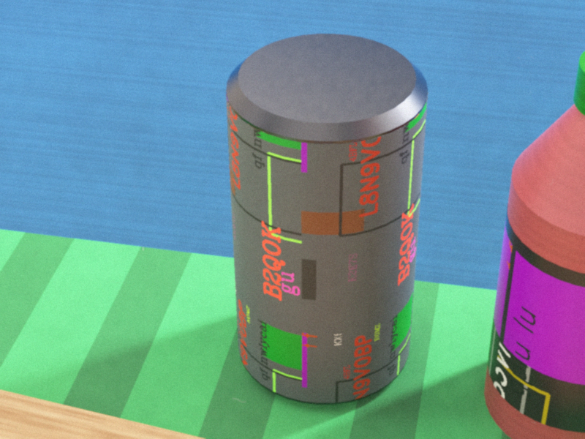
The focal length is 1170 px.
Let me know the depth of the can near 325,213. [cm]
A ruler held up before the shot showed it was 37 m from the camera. That 37 m doesn't fit this picture. I'd estimate 37 centimeters.
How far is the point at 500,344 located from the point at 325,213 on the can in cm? Roughly 8 centimeters.
